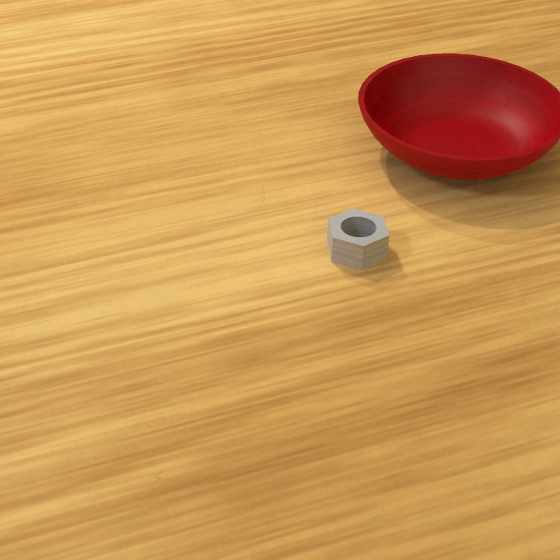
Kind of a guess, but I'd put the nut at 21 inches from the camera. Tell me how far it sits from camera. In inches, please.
23.6 inches

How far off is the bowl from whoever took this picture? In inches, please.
27.8 inches

